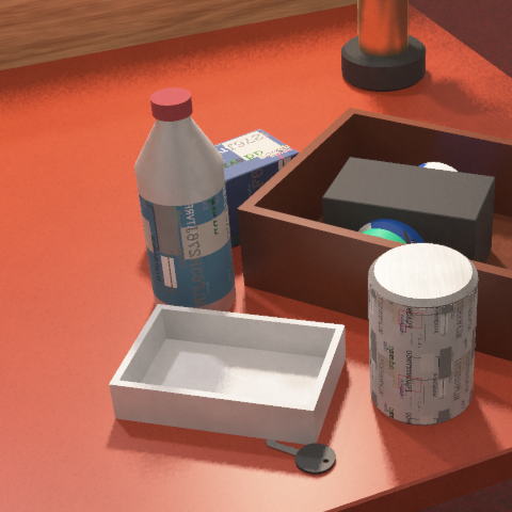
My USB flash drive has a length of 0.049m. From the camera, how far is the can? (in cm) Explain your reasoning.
True span ≈ 12.6 cm
Opposite edges: (422, 243), (422, 425)
Span in pixels = 425 − 243 = 182 px
Focal length ≈ 1110 px
Distance = focal length × true span ÷ span in pixels = 1110 × 12.6 ÷ 182 = 76.8 cm
